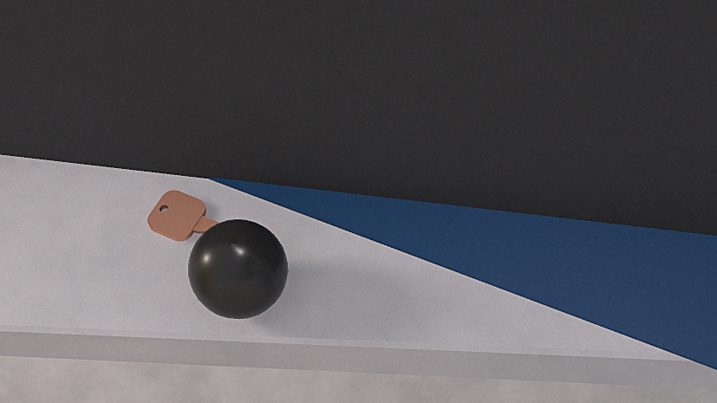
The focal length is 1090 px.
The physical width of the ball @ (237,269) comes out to 3.8 centimeters.
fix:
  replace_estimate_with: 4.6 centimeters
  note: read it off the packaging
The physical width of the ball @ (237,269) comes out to 4.6 centimeters.
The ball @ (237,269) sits 49.7 centimeters from the camera.
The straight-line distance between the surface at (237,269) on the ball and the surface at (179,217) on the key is 8.1 centimeters.
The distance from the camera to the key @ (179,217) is 56.5 centimeters.
